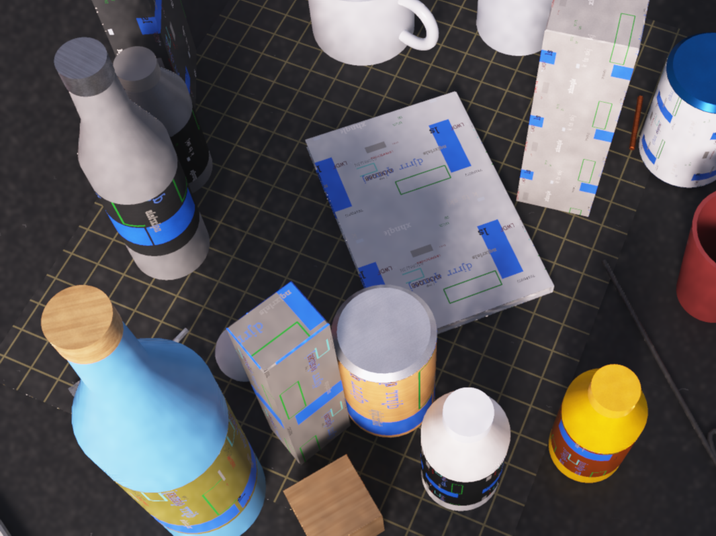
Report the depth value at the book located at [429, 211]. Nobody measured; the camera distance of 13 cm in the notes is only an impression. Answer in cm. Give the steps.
Real size ≈ 13.4 cm
Endpoints: (348, 249), (503, 185)
Apparent size = √((503 - 348)² + (249 - 185)²) = 168 px
Focal length ≈ 990 px
Depth = focal length · real size / apparent size = 990 · 13.4 / 168 = 79.0 cm
